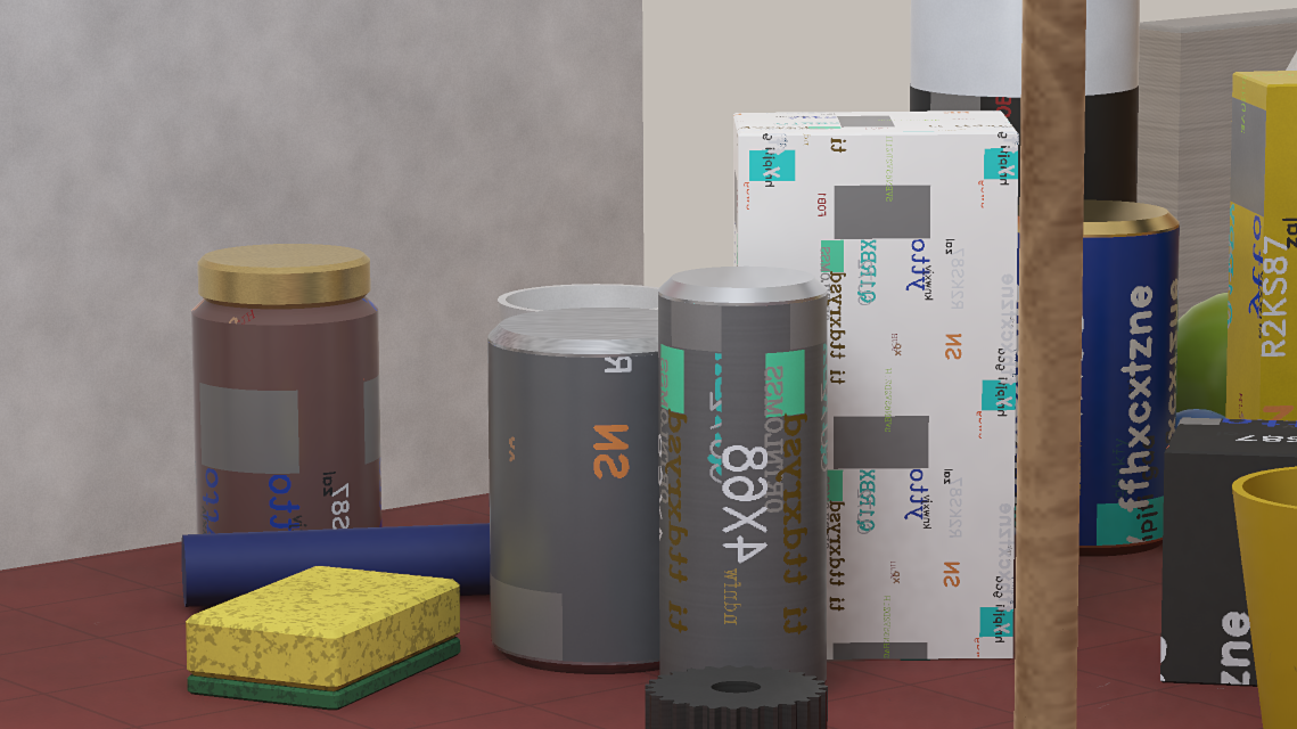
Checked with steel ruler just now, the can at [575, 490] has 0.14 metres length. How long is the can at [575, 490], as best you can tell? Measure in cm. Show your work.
Actual size ≈ 14.0 cm (given)
There's nothing to calculate: the length is 14.0 cm.
